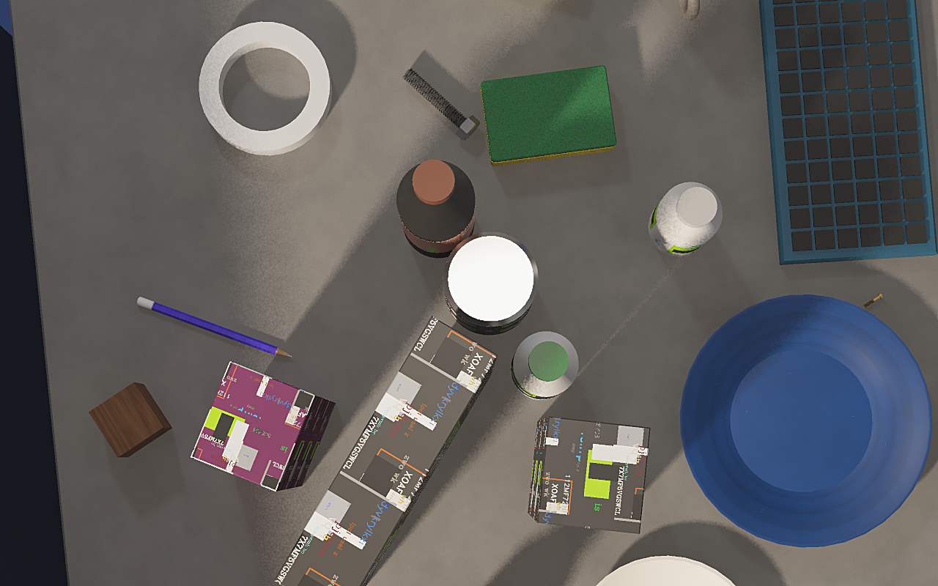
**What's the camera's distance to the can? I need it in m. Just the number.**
1.37

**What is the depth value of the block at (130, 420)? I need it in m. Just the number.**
1.42

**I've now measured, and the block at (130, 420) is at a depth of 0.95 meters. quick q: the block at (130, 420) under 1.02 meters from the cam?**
yes

